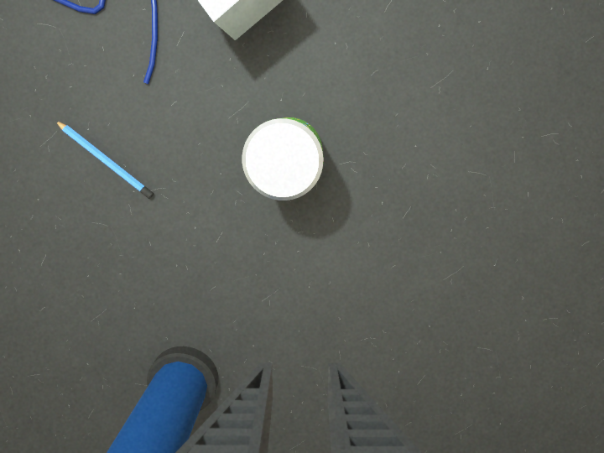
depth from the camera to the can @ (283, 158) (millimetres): 388
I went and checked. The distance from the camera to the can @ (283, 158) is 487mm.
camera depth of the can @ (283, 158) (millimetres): 487
